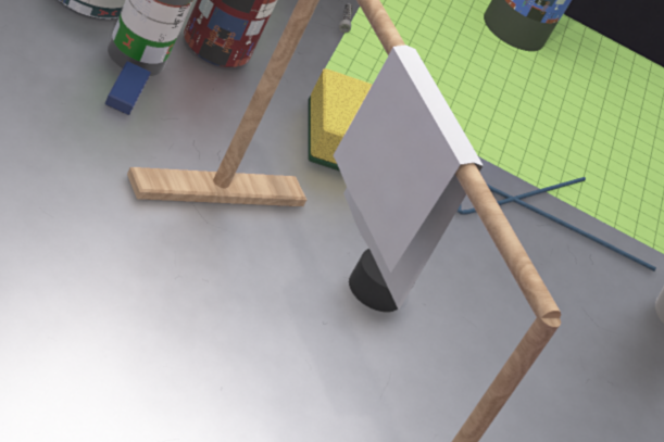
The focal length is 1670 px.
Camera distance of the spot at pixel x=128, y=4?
4.9 ft
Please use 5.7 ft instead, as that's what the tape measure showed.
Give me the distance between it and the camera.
5.7 ft
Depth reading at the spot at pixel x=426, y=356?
5.3 ft
